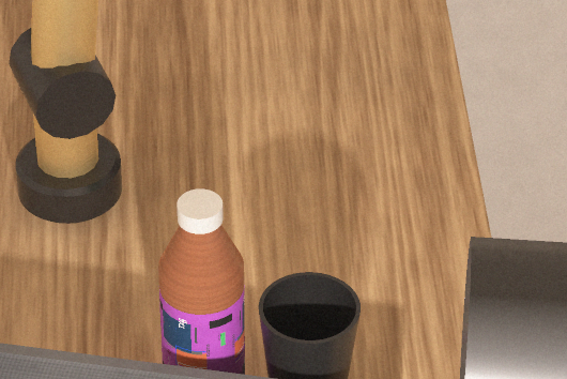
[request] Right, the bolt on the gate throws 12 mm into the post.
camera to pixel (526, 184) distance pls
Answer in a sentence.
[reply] That's 2931 mm.
